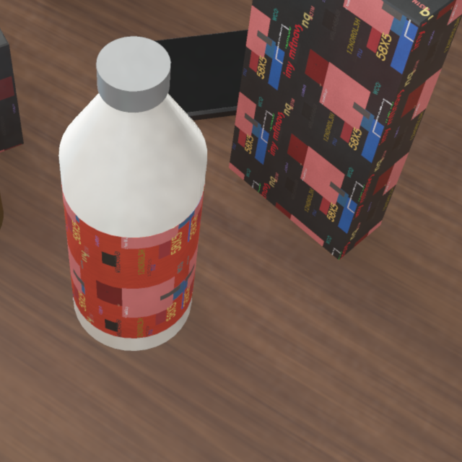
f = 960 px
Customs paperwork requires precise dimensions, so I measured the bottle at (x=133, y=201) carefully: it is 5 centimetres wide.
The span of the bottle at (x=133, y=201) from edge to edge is 5 centimetres.
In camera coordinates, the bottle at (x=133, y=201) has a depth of 32.5 centimetres.
